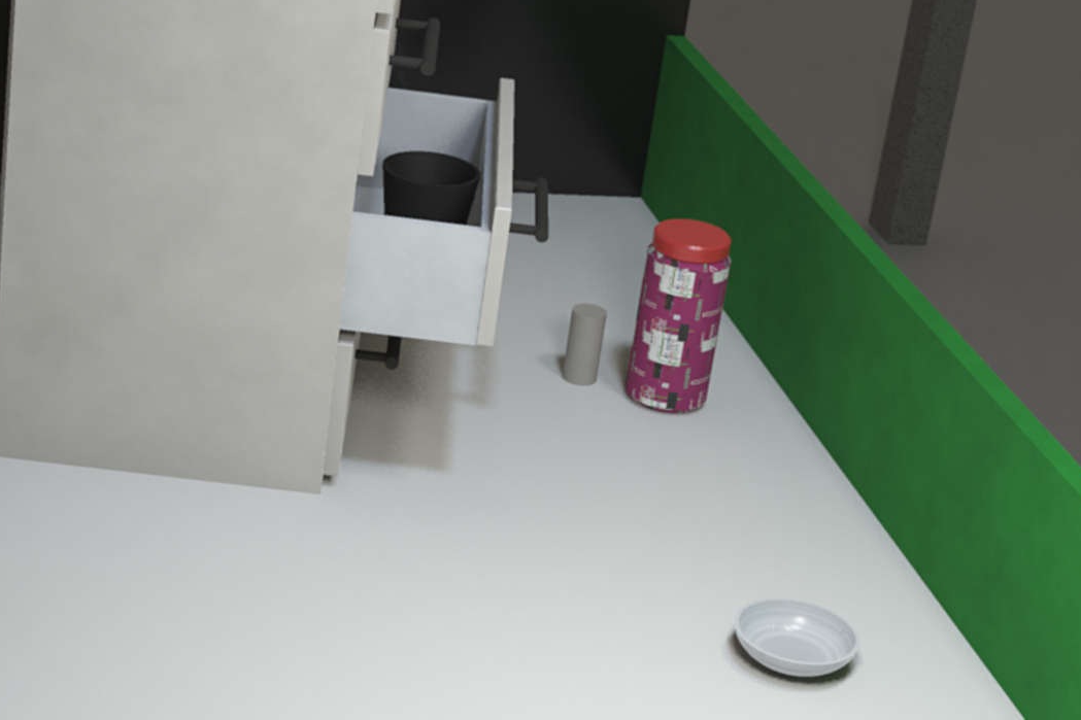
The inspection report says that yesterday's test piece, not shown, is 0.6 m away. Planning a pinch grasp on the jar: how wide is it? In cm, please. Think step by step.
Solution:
Depth ≈ 210.3 cm
Edges: (638, 309), (719, 323)
Size in the image = √((719 - 638)² + (323 - 309)²) = 82 px
Focal length ≈ 2510 px
True size = depth × size in the image / focal length = 210.3 × 82 / 2510 = 6.9 cm
